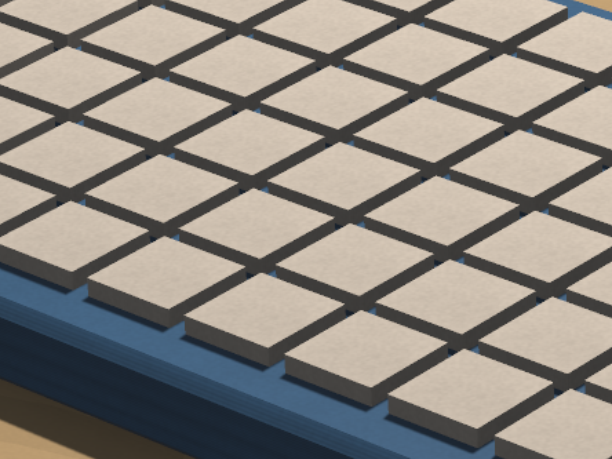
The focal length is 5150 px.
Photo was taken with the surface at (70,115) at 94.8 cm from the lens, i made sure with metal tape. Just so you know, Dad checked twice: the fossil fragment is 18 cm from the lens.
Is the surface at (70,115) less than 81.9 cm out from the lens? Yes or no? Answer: no
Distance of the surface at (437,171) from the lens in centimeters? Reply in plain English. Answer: The surface at (437,171) is at a depth of 92.1 cm.
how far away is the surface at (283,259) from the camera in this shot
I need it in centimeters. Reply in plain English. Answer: In camera coordinates, the surface at (283,259) has a depth of 89.5 cm.
